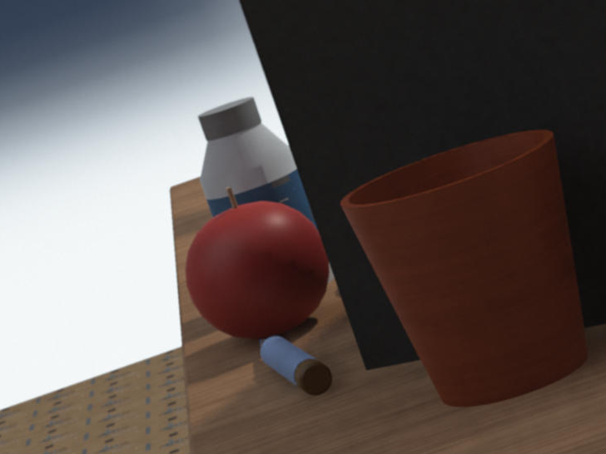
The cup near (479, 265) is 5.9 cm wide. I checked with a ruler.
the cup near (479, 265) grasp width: 5.9 cm.
